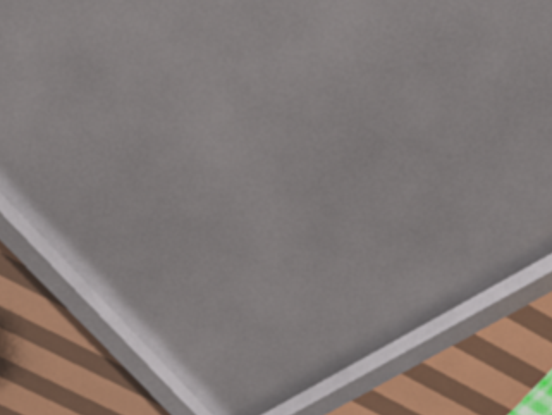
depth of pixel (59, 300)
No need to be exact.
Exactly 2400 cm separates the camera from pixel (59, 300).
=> Roughly 33 cm. The 2400 cm figure must have the wrong number or unit.
